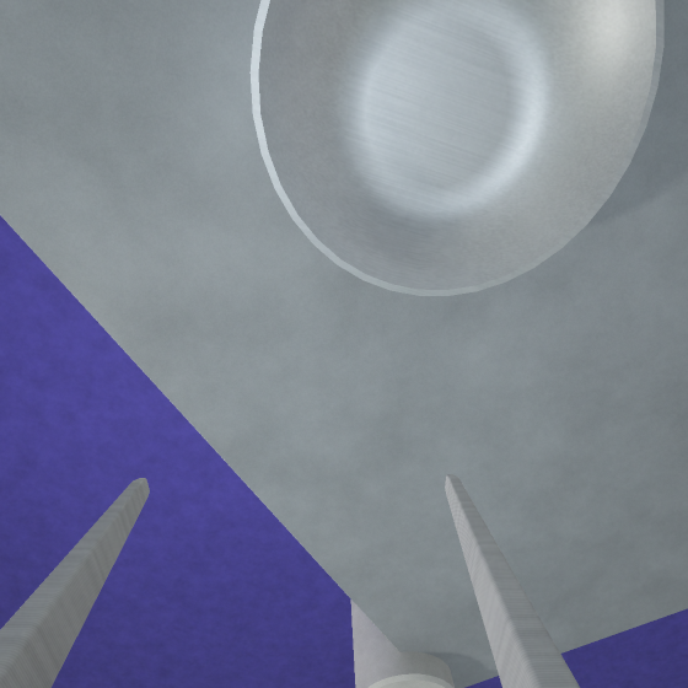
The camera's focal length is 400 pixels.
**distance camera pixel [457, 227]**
19.7 cm

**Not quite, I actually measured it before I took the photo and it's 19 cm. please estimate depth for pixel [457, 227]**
19 cm

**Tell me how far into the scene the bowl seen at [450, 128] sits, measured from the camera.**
17.7 cm

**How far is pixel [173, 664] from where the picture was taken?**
168 cm

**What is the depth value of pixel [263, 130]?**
15 cm

